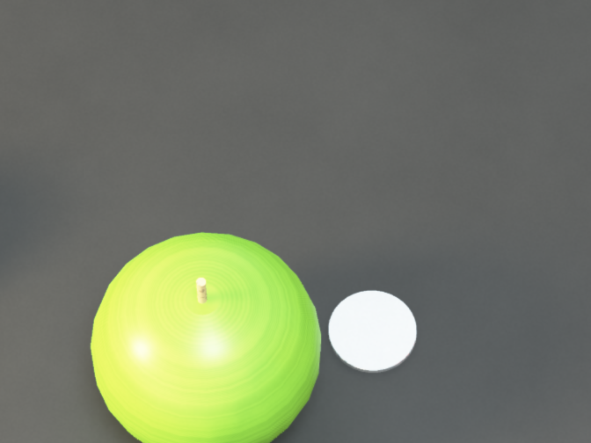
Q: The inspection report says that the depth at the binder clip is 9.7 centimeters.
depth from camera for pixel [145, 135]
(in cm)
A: 63.6 centimeters.
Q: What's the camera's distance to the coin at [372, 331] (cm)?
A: 60.2 centimeters.
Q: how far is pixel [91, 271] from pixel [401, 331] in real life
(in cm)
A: 9.3 centimeters.
